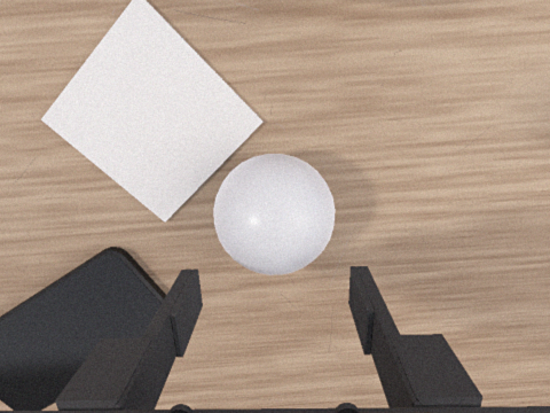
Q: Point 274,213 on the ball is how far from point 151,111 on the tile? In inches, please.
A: 3.4
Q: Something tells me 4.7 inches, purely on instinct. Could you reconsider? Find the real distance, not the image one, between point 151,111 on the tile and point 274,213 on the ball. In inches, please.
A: 3.4
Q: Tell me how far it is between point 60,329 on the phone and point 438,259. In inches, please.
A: 9.3
